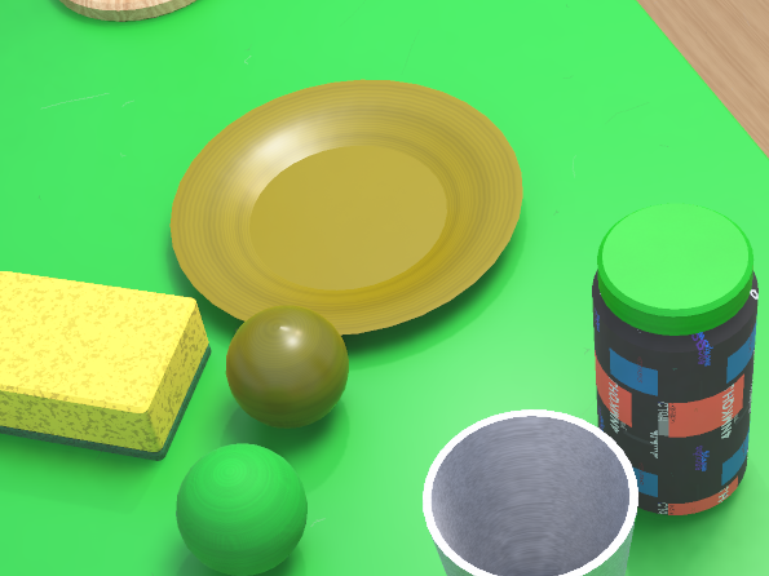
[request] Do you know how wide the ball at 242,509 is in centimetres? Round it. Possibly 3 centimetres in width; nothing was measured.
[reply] Just about 5 centimetres.
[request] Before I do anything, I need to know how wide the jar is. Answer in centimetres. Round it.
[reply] roughly 6 centimetres
